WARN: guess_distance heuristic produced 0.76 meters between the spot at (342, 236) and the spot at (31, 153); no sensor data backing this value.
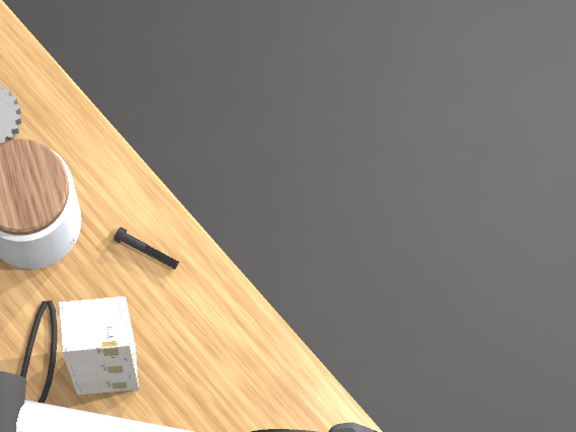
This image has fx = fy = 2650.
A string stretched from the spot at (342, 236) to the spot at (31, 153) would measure 0.91 meters.
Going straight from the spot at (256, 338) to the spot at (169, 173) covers 0.8 meters.
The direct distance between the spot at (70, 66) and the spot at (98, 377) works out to 0.94 meters.
